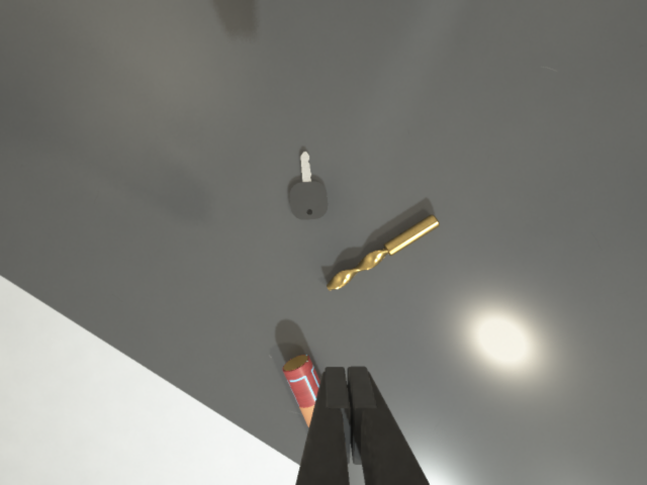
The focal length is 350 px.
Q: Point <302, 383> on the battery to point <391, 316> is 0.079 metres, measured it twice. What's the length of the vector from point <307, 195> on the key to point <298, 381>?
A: about 0.129 metres
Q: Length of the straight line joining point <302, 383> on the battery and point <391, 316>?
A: 0.079 metres
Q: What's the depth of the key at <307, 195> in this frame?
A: about 0.244 metres
